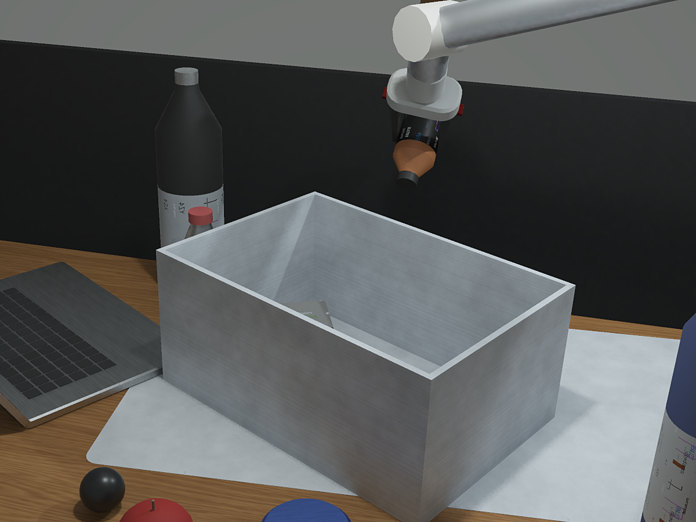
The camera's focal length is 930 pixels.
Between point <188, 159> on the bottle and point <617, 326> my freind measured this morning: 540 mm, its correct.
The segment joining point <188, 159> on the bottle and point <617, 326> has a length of 540 mm.
